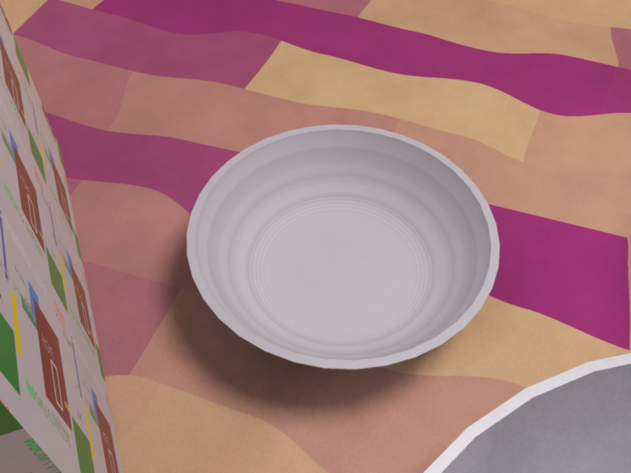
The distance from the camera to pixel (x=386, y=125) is 12.3 in.
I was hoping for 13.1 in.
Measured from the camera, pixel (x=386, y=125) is 12.3 in away.
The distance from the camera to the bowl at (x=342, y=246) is 10.3 in.
